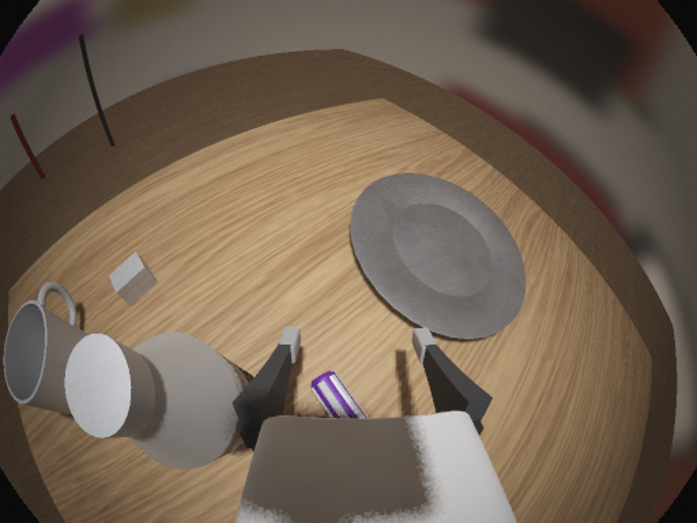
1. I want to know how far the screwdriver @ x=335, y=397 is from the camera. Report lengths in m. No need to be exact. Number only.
0.17
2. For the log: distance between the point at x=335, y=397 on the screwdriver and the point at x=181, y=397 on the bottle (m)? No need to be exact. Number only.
0.13
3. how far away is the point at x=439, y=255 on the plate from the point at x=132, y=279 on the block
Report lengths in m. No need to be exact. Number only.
0.34
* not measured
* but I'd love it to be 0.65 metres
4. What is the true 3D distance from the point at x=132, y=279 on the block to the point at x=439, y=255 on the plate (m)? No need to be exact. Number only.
0.34
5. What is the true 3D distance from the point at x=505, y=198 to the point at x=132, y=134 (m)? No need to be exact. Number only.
2.9
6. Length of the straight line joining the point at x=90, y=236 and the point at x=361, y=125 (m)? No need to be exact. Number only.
0.51
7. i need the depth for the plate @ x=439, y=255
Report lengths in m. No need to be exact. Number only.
0.29
